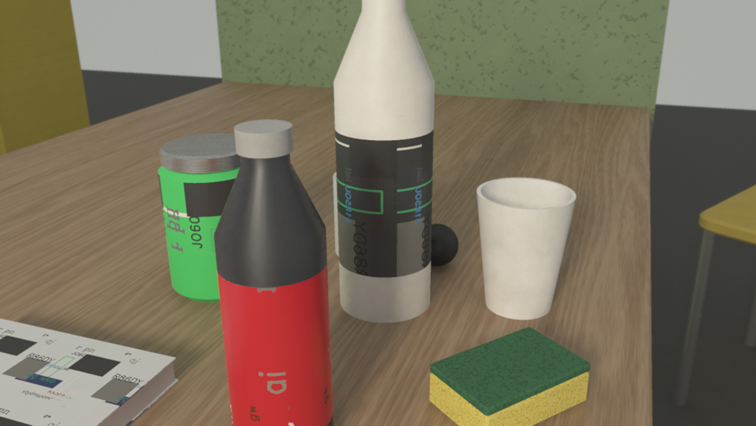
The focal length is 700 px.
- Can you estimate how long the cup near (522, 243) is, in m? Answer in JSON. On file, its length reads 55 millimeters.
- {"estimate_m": 0.055}
